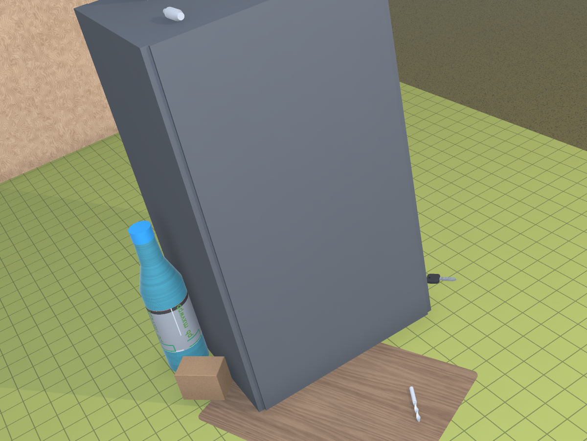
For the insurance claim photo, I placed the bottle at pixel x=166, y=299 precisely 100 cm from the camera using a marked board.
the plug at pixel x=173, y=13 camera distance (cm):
75.4
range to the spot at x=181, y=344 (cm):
104.2
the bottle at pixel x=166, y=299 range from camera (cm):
100
